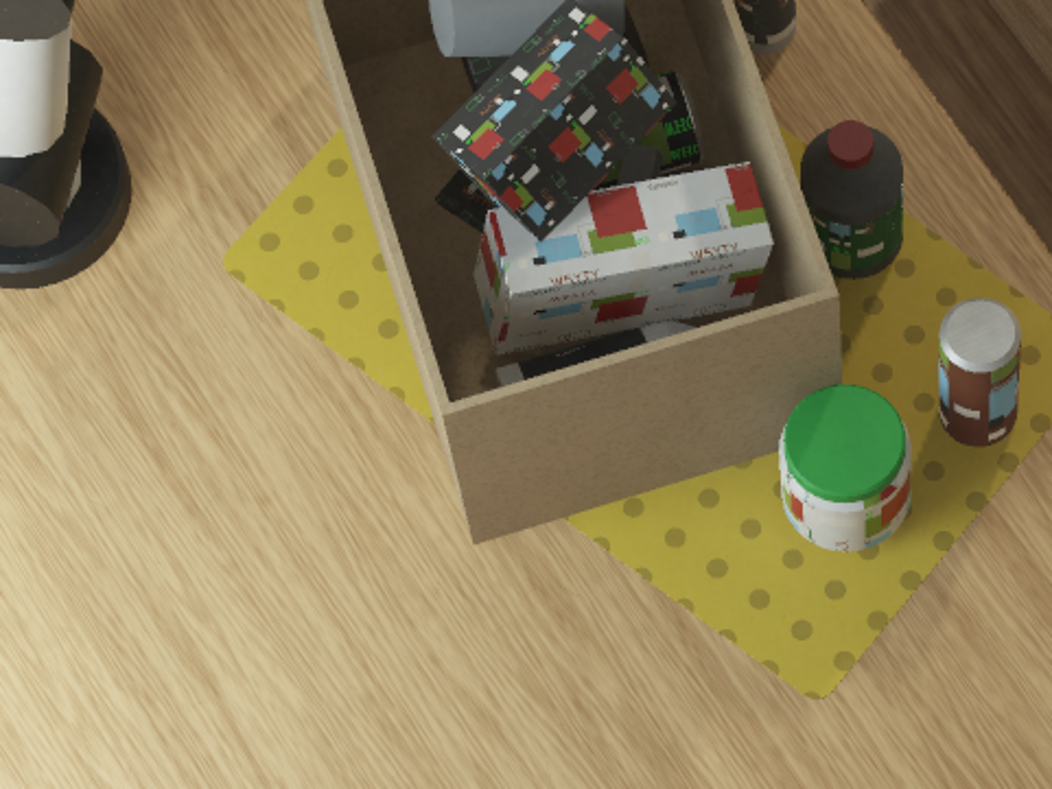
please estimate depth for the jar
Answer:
Looks like 2.95 meters.
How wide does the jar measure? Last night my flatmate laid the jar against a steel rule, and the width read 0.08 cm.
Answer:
0.08 cm can't be right. It looks like about 0.08 meters.
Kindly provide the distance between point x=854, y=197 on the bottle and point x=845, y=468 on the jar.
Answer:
About 0.19 meters, straight-line.
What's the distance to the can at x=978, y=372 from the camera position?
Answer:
Estimated at 2.95 meters.
